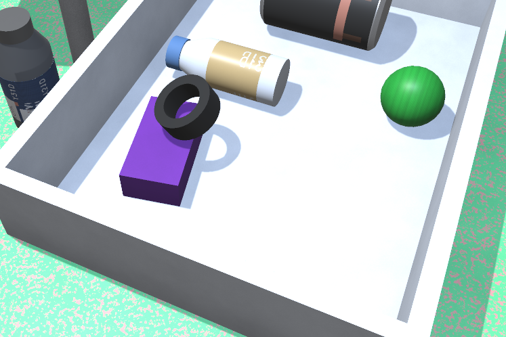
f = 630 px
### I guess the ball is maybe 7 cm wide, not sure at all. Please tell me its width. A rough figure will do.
Looks like 5 cm.

